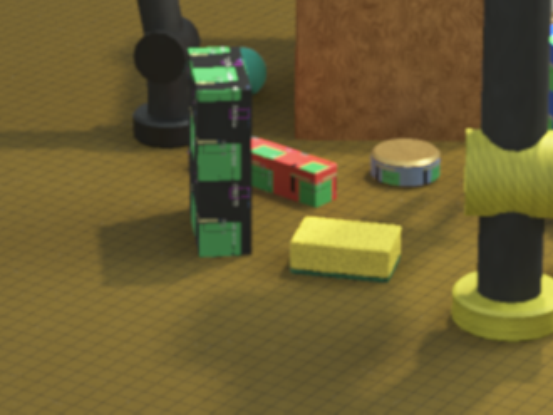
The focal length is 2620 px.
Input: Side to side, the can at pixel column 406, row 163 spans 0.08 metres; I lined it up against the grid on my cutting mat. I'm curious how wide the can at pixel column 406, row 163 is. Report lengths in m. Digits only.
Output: 0.08
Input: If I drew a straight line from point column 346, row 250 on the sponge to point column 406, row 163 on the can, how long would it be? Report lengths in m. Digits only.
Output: 0.27
